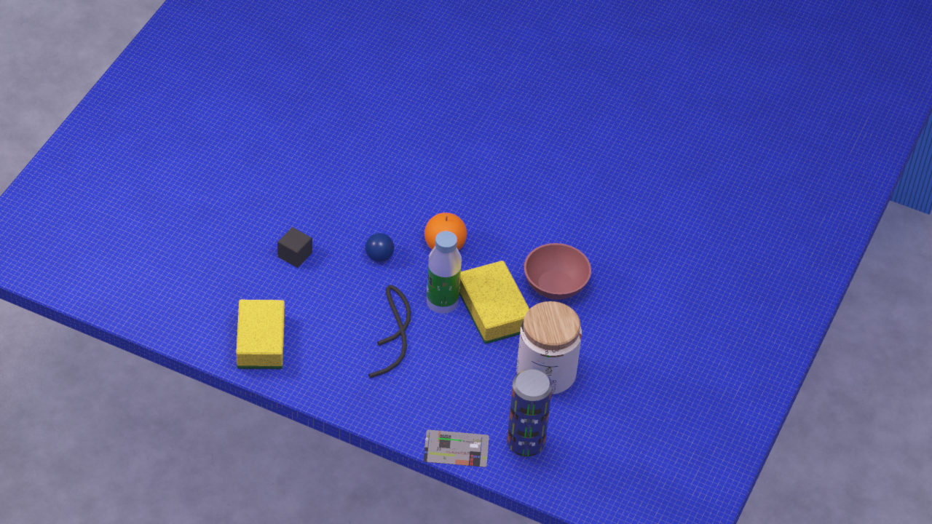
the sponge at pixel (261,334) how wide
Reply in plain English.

Looks like 0.06 m.

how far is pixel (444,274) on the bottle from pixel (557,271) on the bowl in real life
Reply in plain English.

I get 0.2 m.

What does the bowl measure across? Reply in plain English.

Somewhere near 0.1 m.

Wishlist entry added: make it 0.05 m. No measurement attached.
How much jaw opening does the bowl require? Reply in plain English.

roughly 0.1 m

